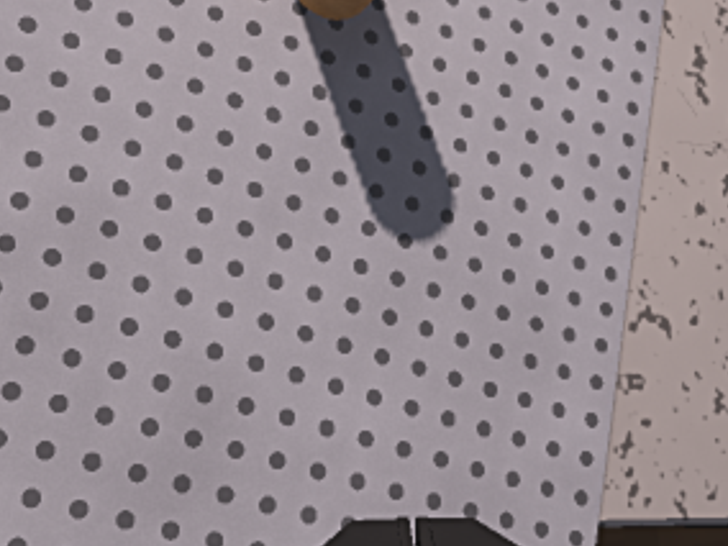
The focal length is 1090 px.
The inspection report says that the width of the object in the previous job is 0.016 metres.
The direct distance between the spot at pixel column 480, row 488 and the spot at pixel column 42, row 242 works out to 0.139 metres.
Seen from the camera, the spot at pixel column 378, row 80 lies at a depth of 0.325 metres.
